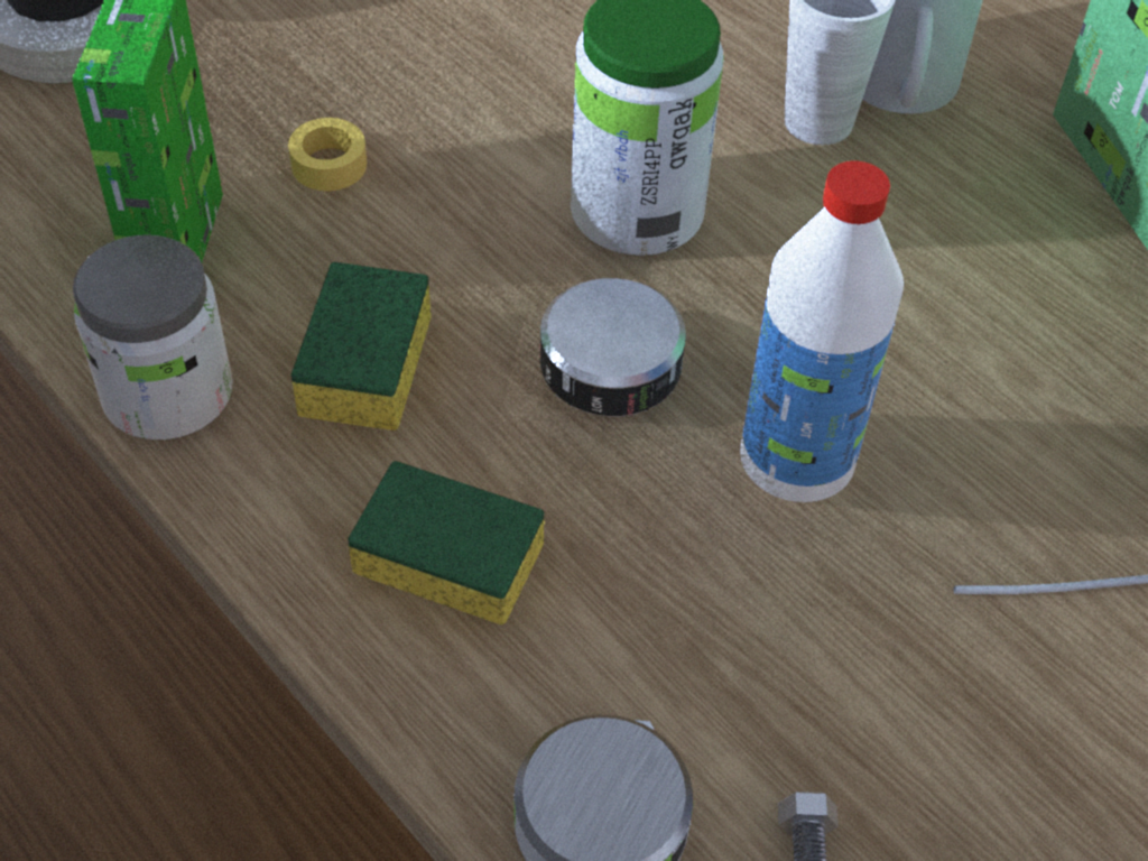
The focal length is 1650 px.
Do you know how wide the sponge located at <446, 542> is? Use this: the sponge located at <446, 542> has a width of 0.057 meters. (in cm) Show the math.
Physical span = 5.7 cm (as stated)
No estimate is needed, so the answer is 5.7 cm.
